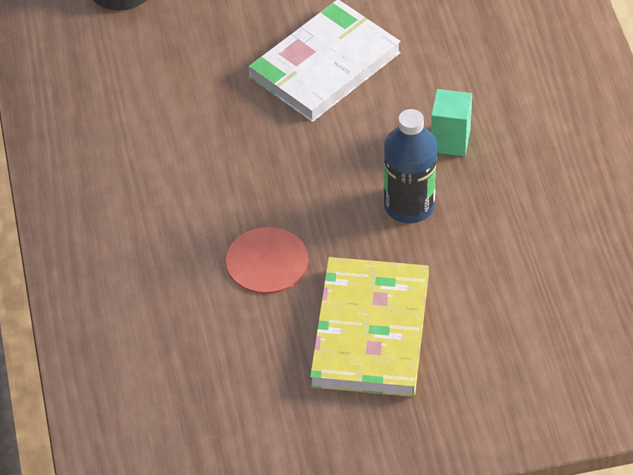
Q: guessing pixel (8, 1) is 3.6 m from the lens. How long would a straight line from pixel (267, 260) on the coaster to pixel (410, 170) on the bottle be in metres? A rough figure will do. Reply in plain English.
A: The vector from pixel (267, 260) on the coaster to pixel (410, 170) on the bottle has a length of 0.2 m.
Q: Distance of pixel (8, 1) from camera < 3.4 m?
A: yes
